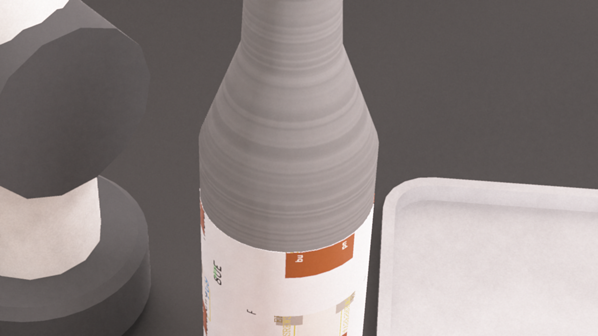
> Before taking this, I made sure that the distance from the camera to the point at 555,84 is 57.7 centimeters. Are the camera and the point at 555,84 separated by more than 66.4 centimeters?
no
